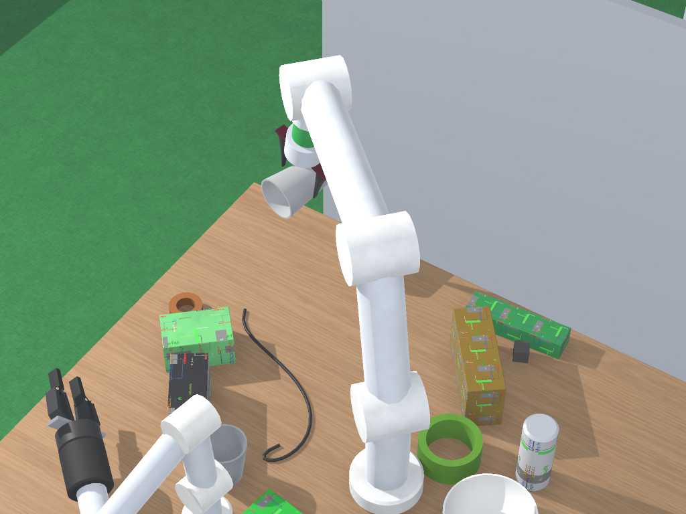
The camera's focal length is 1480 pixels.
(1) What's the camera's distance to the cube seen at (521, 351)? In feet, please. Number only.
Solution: 8
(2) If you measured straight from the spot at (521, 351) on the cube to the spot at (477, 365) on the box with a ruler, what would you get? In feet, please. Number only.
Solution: 0.4
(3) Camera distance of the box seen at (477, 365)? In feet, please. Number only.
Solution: 7.6
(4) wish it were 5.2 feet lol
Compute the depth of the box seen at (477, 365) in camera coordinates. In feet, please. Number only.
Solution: 7.6
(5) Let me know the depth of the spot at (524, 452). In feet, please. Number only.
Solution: 7.3
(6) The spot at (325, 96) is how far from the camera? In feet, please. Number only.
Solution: 7.3
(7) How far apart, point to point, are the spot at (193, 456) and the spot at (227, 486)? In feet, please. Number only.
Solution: 0.3
